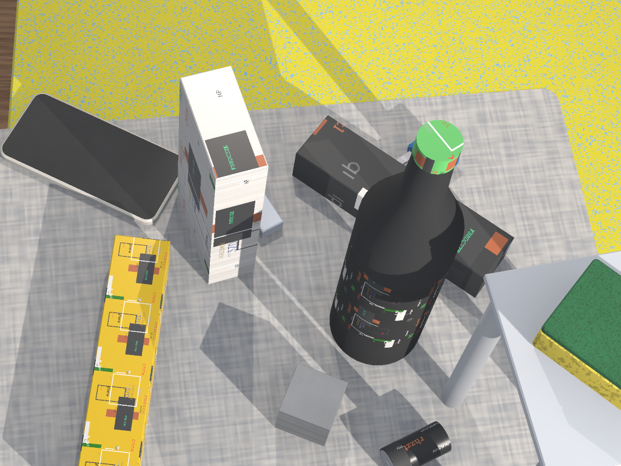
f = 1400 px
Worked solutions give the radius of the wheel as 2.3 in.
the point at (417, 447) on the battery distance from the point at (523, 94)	14.1 in
